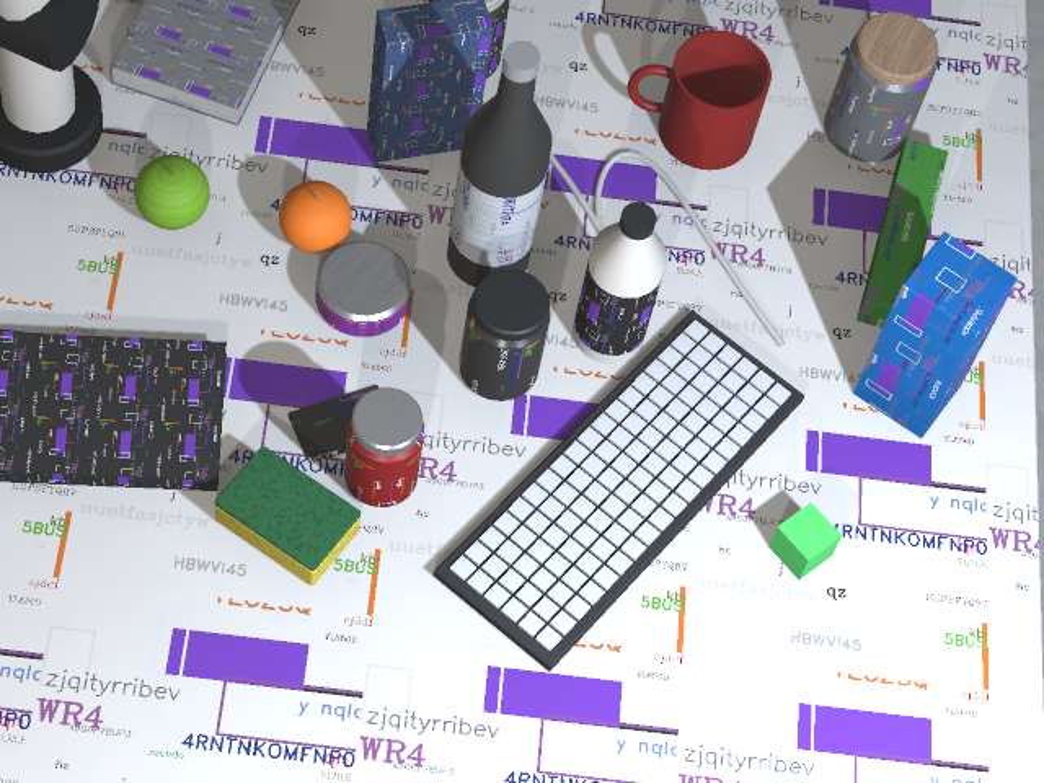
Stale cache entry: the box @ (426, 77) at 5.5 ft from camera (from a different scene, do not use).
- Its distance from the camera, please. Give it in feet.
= 7.1
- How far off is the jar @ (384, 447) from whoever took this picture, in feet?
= 6.6
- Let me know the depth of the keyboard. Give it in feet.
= 6.9
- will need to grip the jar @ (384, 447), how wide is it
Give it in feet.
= 0.2
